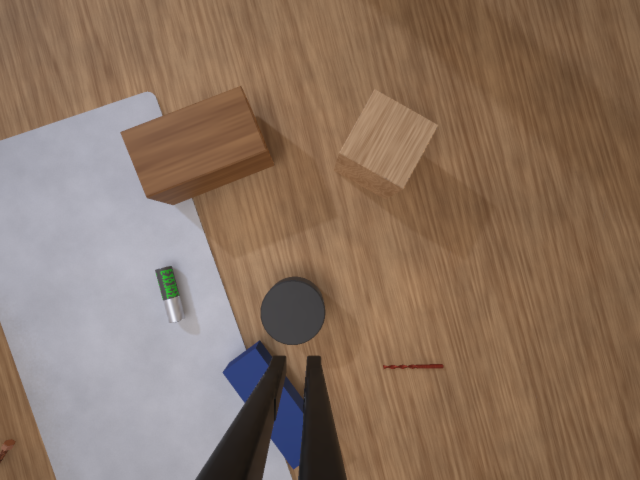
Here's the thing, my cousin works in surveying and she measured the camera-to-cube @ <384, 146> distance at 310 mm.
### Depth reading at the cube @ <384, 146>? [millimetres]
310 mm from the camera.

